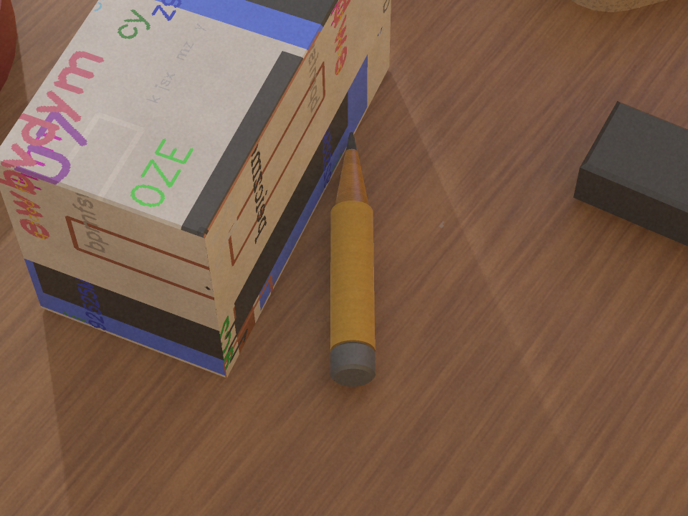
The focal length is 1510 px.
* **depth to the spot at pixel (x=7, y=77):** 51 centimetres.
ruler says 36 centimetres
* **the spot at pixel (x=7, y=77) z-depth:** 36 centimetres.
